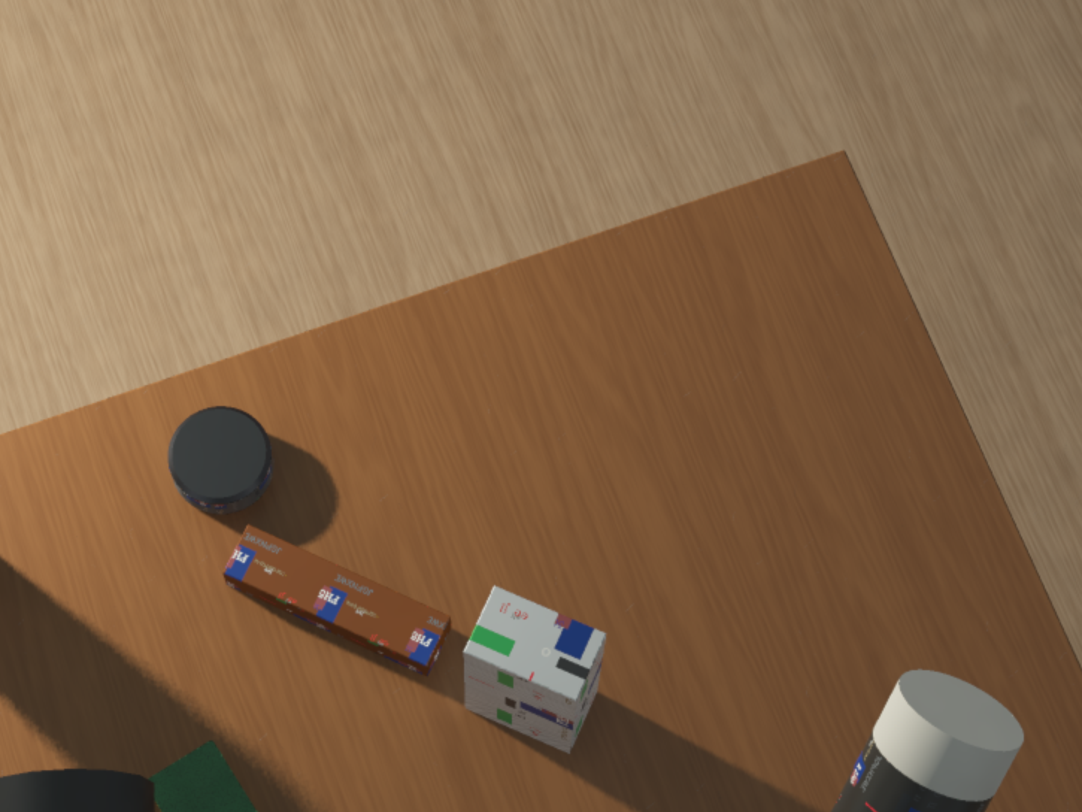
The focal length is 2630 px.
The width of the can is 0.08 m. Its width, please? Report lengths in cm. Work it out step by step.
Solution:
True size ≈ 8.0 cm (from the question)
There's nothing to calculate: the width is 8.0 cm.
